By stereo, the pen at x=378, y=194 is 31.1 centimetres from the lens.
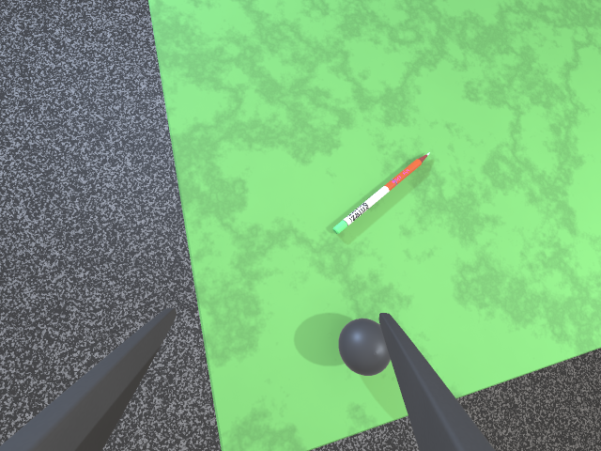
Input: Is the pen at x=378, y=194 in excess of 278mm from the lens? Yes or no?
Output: Yes.
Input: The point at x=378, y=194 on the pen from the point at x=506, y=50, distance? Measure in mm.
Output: 322mm.
